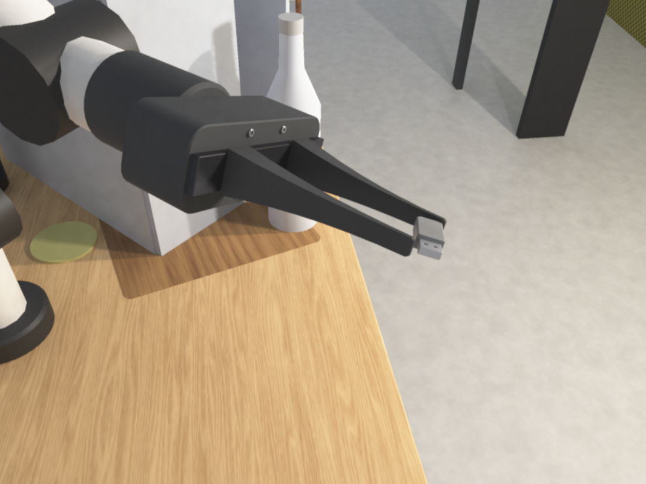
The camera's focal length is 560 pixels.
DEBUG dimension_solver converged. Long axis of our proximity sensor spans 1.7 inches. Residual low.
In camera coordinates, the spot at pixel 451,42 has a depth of 150.7 inches.
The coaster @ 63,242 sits 31.6 inches from the camera.
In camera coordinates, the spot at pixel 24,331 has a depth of 25.2 inches.
